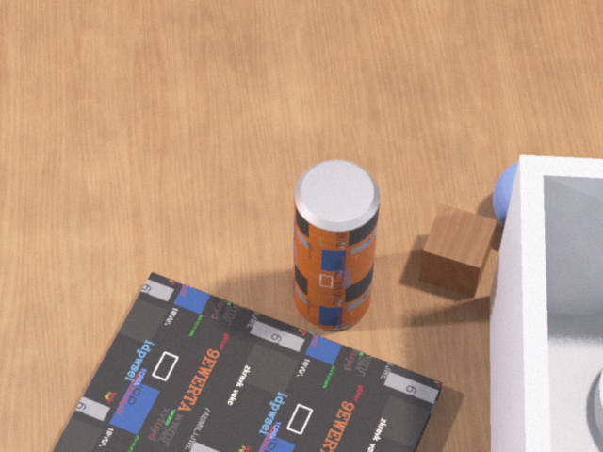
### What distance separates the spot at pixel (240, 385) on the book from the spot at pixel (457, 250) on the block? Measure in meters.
It comes to 0.171 m.

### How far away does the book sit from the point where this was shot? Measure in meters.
1.068 m or so.

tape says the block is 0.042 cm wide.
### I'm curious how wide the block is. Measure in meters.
0.042 cm can't be right. It looks like about 0.042 m.

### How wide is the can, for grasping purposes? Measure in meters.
It's about 0.051 m across.

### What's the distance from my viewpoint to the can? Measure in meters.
About 1.01 m.

